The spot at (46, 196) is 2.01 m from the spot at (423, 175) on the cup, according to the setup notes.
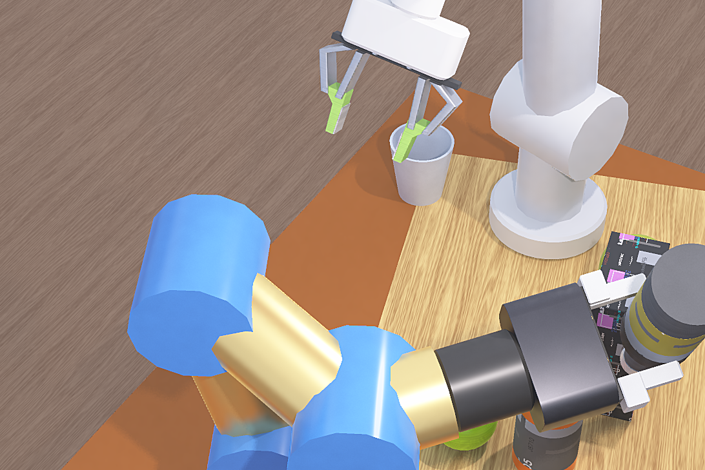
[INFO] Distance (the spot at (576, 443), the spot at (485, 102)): 0.74 m
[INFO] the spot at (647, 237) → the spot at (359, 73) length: 0.52 m
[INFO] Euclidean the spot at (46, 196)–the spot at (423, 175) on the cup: 2.01 m
